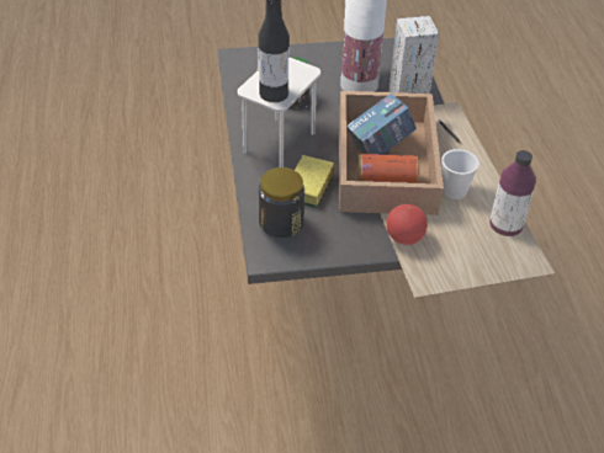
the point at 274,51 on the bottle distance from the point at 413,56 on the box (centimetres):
38
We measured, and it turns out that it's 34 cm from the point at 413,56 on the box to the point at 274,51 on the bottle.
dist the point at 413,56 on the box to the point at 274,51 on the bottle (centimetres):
34
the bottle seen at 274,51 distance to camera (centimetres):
148
